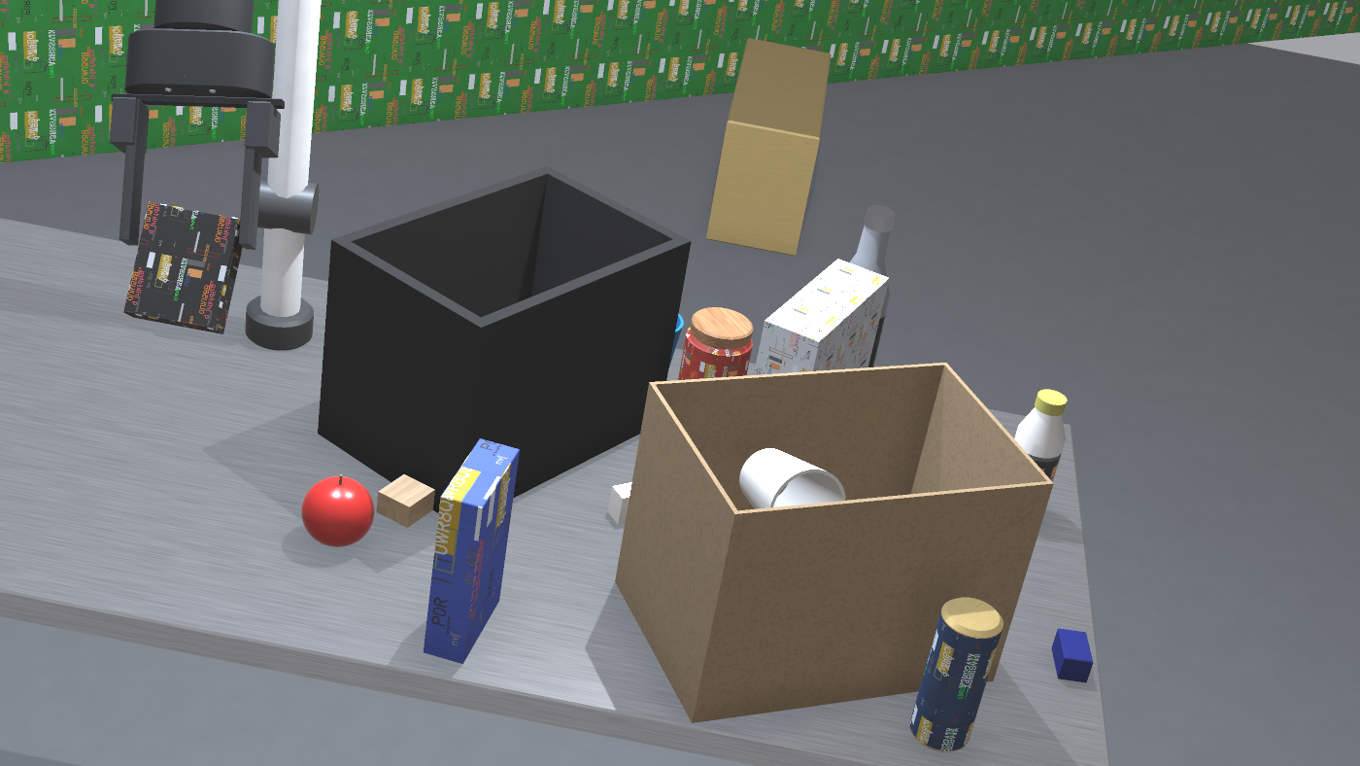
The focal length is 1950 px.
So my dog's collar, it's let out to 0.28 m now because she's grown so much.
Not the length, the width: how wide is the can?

0.05 m

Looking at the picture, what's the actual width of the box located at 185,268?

0.08 m

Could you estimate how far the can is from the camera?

1.64 m

